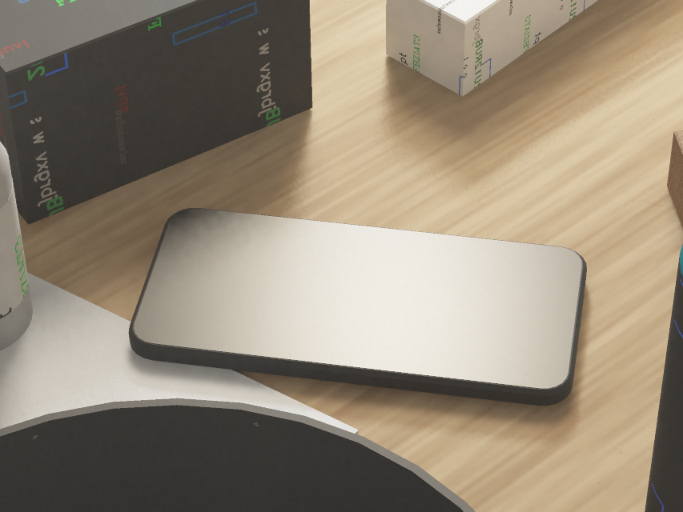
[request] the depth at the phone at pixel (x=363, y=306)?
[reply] 74.7 cm
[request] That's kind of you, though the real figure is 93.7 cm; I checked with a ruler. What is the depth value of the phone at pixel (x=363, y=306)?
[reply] 93.7 cm
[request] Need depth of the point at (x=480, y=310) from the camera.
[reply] 93.4 cm
